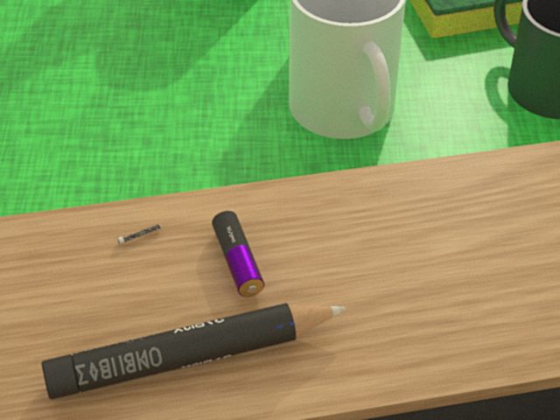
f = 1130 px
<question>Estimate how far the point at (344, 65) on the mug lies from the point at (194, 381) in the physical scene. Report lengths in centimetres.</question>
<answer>About 36.9 cm</answer>
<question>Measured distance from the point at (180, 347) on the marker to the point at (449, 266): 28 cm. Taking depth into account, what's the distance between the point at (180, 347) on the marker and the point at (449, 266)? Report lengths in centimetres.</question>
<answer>28 cm</answer>
